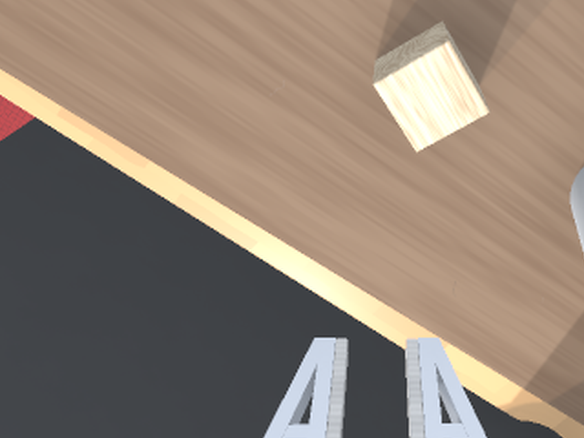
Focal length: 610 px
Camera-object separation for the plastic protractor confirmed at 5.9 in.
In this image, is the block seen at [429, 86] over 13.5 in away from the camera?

No.

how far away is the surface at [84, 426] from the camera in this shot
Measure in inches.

25.4 in.

